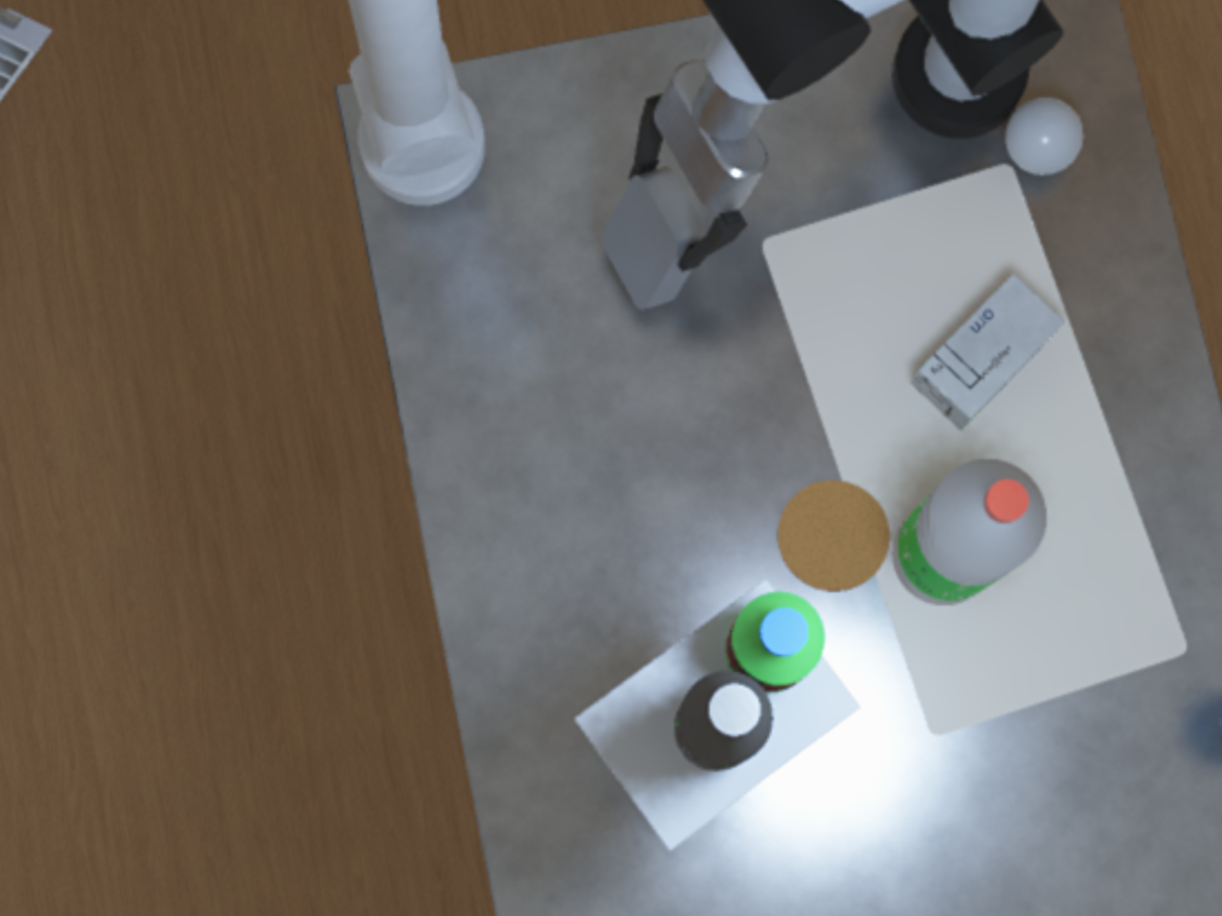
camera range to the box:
1.83 meters
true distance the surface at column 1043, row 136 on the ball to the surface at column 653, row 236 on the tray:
0.35 meters
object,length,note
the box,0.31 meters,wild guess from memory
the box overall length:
0.13 meters
